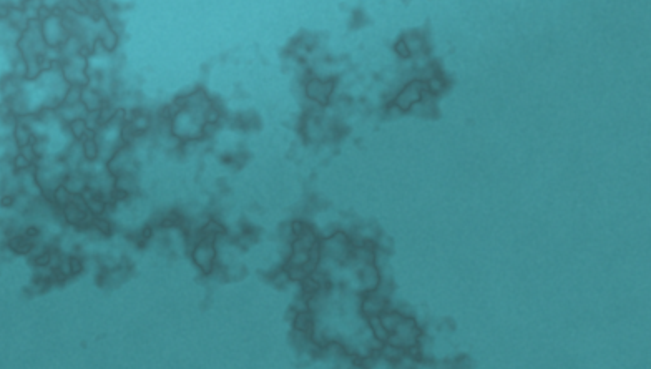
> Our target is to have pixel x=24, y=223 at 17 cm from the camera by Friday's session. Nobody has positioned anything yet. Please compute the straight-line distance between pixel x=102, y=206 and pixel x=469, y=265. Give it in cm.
I'd say 4.7 centimeters.
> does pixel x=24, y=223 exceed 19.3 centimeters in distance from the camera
no
